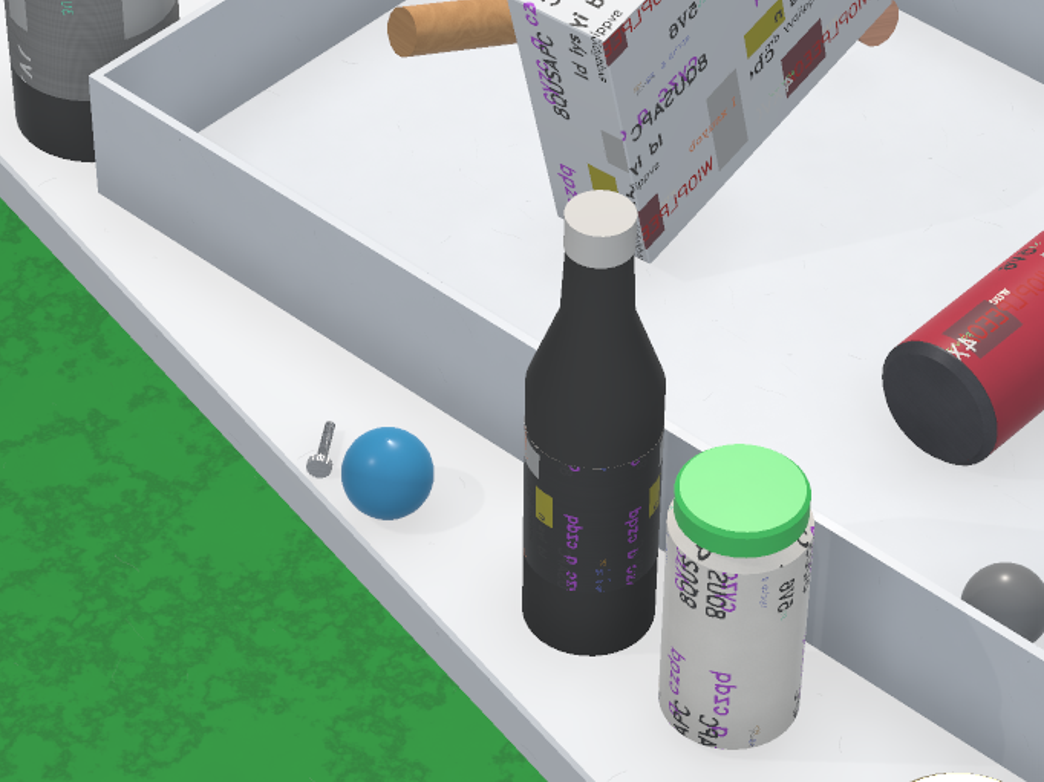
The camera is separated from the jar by 159 centimeters.
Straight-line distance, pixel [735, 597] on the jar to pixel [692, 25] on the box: 33 centimeters.
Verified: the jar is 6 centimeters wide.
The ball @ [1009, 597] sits 166 centimeters from the camera.
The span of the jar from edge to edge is 6 centimeters.
